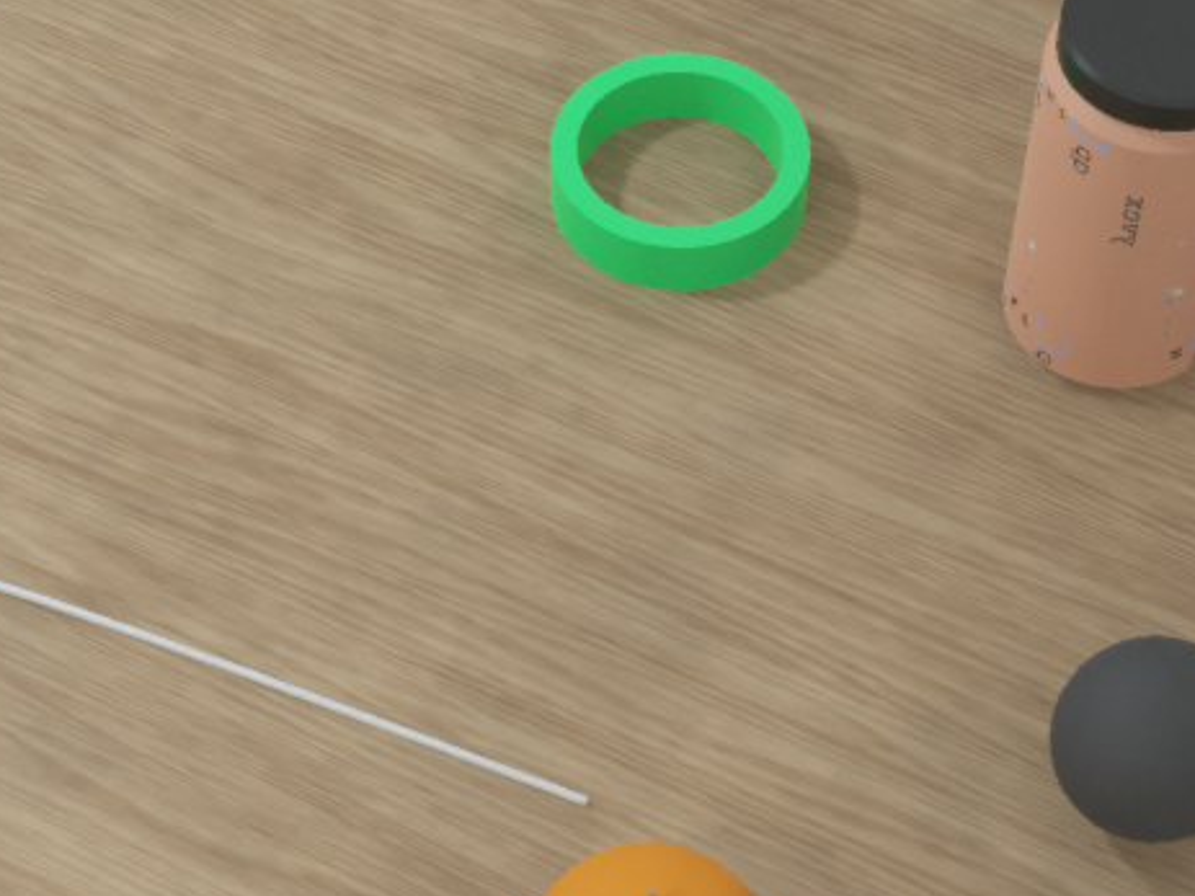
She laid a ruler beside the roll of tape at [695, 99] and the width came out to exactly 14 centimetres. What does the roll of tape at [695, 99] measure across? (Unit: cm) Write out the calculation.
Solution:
Real size: about 14.0 cm (as stated)
So the width is 14.0 cm.
